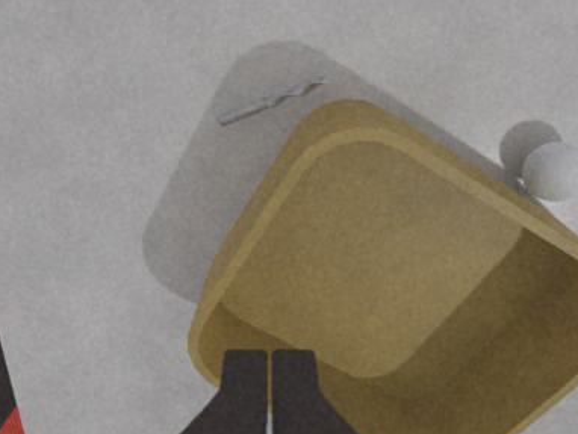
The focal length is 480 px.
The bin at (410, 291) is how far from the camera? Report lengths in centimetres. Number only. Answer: 39.2
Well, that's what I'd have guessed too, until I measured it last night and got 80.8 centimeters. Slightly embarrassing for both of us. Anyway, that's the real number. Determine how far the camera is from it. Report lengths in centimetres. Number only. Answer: 80.8
